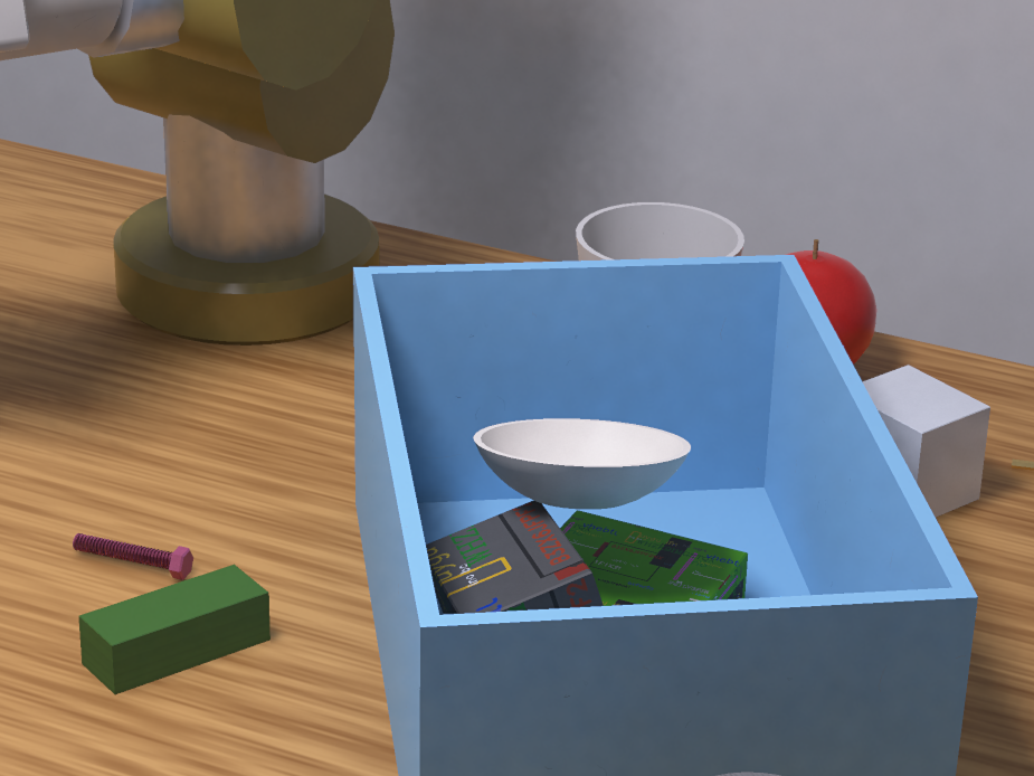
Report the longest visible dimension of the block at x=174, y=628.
3.2 inches
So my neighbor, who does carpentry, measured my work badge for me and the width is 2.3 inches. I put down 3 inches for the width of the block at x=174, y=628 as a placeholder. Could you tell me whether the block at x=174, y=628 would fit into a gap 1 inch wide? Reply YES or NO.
NO
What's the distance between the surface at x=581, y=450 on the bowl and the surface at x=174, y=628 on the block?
7.4 inches
